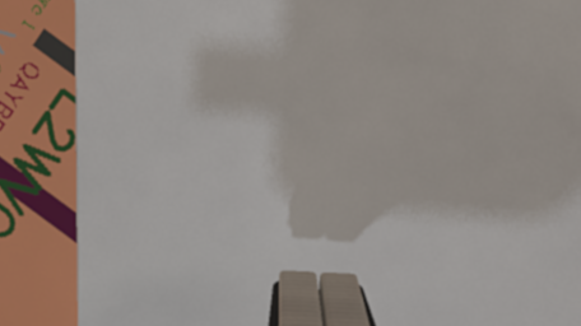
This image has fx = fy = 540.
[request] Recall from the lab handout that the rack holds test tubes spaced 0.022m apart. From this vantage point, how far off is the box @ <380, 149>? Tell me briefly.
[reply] 0.133m or so.
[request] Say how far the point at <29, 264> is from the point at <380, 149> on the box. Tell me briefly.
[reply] Somewhere around 0.109m.
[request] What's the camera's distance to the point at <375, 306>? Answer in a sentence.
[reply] The camera is 0.137m from the point at <375, 306>.
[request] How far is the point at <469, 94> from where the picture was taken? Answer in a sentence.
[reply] The point at <469, 94> sits about 0.131m away.
